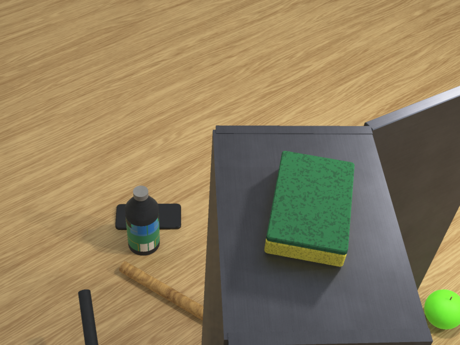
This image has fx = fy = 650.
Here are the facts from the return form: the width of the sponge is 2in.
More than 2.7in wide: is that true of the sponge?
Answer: no
